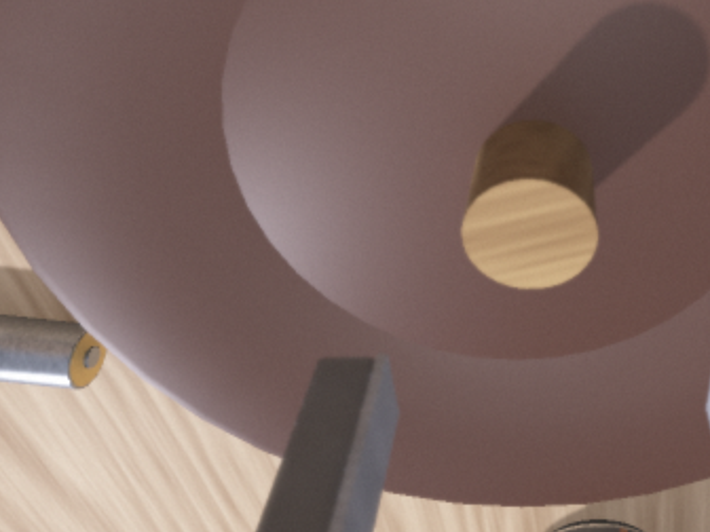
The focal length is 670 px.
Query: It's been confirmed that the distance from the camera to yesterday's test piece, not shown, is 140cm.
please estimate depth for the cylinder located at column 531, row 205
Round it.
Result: 13cm
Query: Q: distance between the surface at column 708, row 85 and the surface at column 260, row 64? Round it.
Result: 10cm
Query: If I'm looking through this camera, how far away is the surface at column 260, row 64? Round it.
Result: 16cm
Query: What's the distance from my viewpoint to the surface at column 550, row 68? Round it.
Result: 14cm
